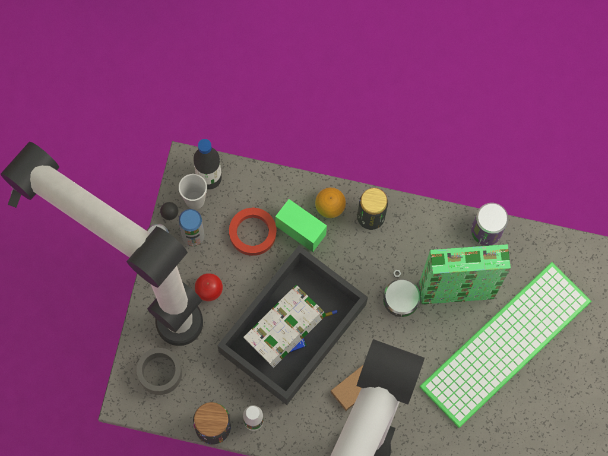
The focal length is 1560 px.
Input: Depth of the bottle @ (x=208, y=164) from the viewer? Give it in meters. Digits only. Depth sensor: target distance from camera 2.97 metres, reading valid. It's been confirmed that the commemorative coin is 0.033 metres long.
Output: 2.97
